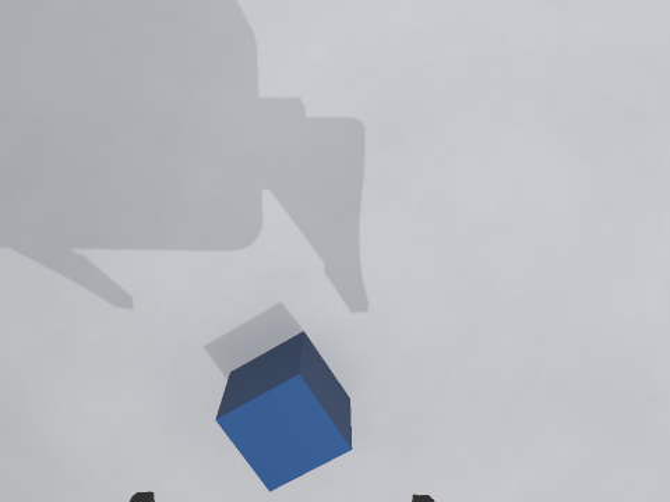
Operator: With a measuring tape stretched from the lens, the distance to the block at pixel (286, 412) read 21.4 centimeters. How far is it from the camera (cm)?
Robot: 21.4 centimeters.
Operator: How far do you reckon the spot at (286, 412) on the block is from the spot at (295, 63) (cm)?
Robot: 10.9 centimeters.
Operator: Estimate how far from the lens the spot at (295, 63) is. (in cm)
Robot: 21.2 centimeters.
